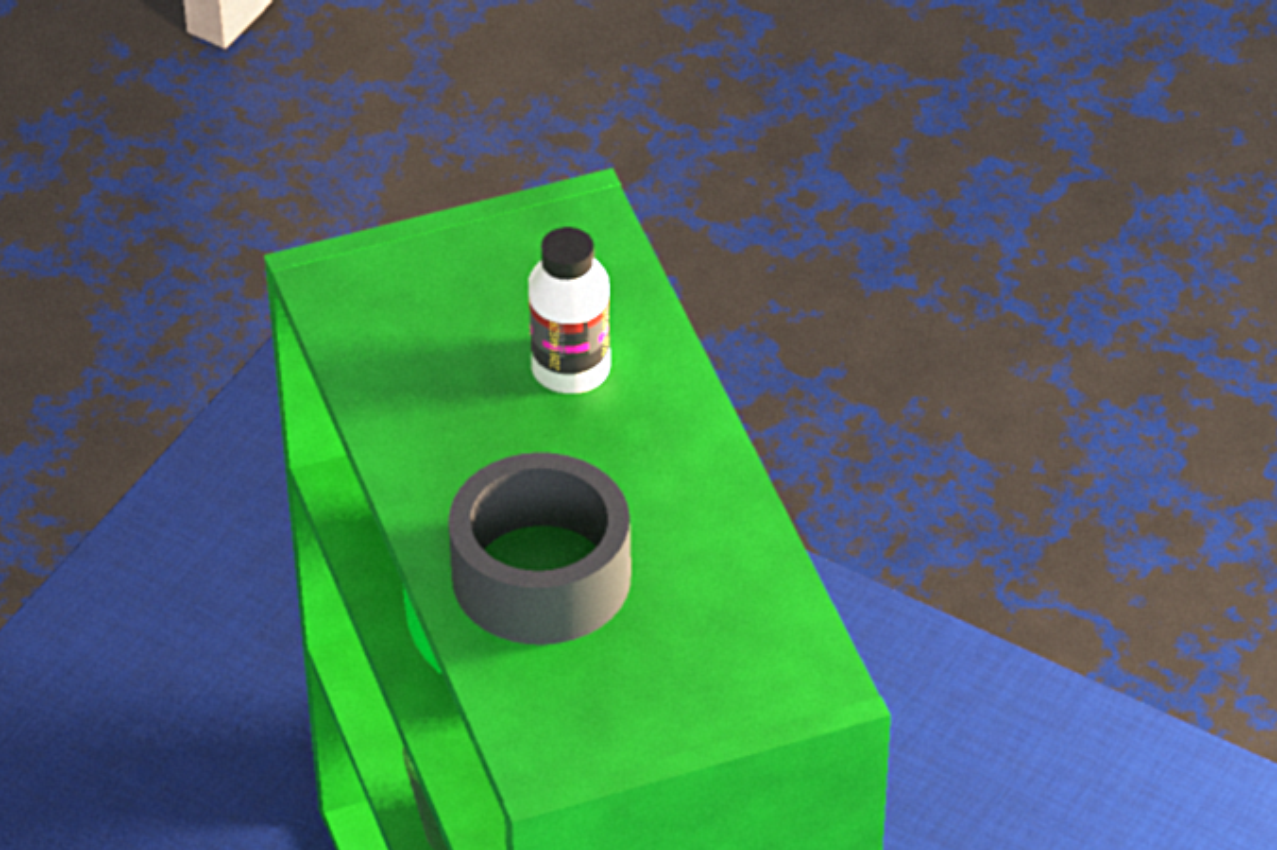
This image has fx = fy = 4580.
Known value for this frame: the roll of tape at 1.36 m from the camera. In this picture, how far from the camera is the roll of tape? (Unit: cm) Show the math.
Distance from the camera ≈ 136.0 cm, as given
No estimate is needed, so the answer is 136.0 cm.
